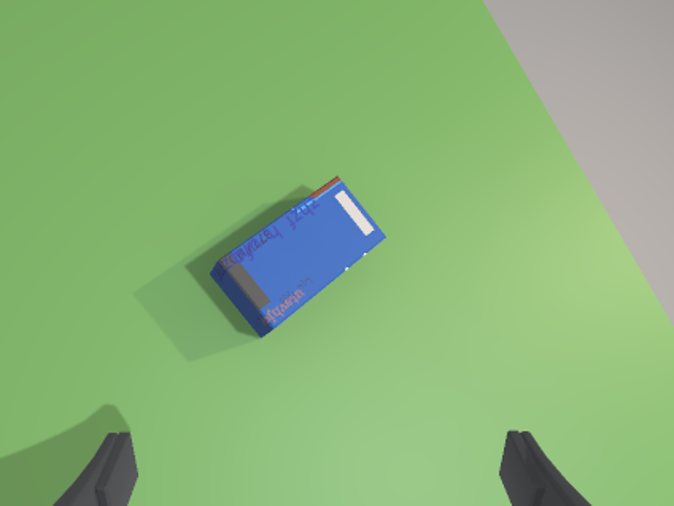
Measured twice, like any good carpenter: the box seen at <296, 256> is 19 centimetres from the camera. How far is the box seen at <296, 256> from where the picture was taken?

The distance from the camera to the box seen at <296, 256> is 19 centimetres.

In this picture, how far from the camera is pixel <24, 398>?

The camera is separated from pixel <24, 398> by 15.9 centimetres.

